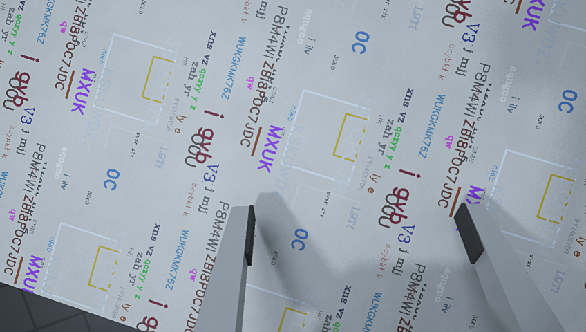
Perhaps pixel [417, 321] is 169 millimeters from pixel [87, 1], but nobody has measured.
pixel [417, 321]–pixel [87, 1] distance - 193 millimeters
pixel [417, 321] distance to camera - 145 millimeters
